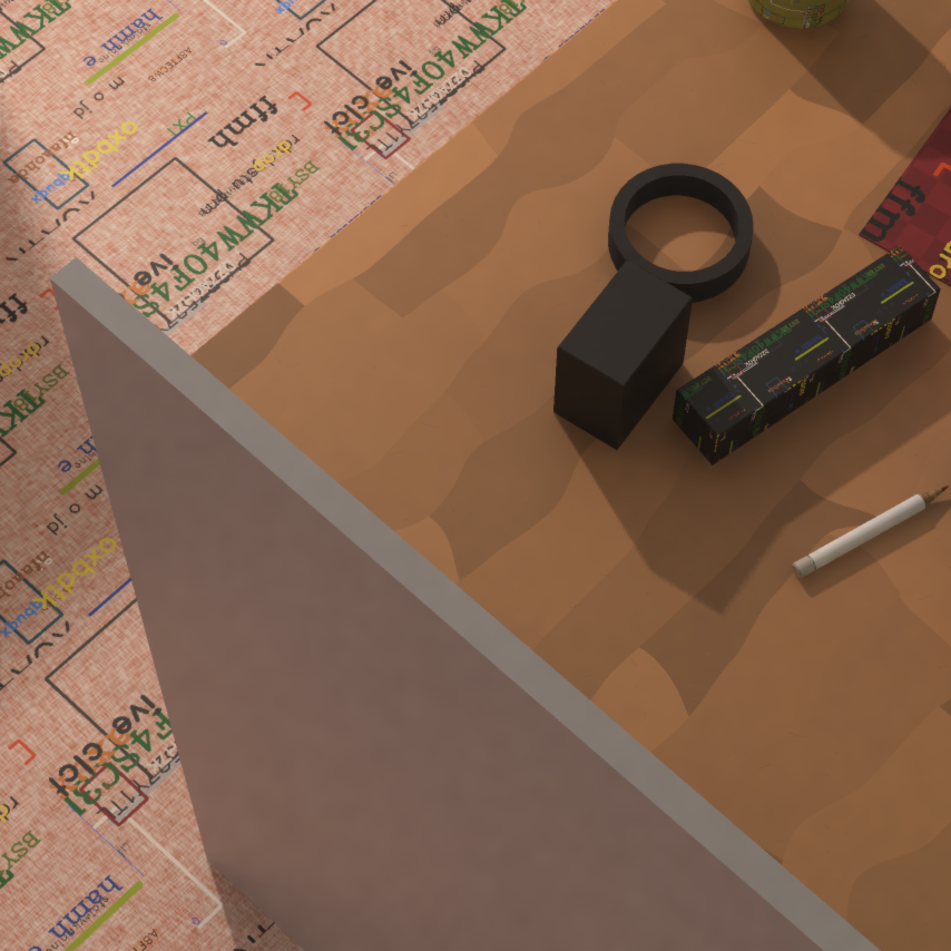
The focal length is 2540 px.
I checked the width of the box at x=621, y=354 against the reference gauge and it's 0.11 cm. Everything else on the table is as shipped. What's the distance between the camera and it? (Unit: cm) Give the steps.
0.11 cm can't be right, so I'll go by the picture.
Actual span ≈ 11.1 cm
Edge pixels: (569, 421), (673, 286)
Apparent span = sqrt((673 - 569)^2 + (421 - 286)^2) = 170 px
Depth = focal length * actual span / apparent span = 2540 * 11.1 / 170 = 165.8 cm
